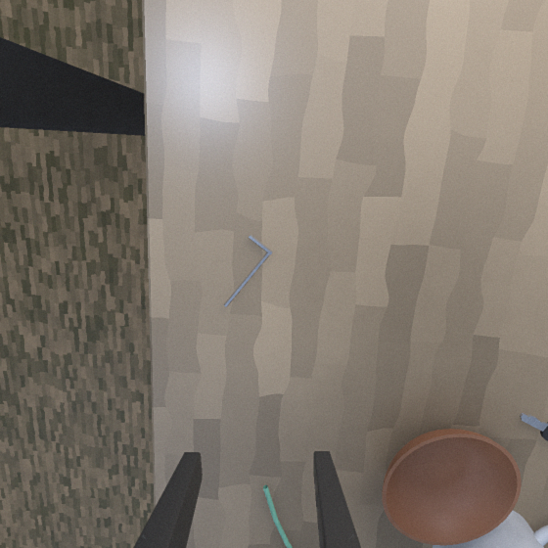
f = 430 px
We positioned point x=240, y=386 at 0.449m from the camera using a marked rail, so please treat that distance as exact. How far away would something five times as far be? 2.245m
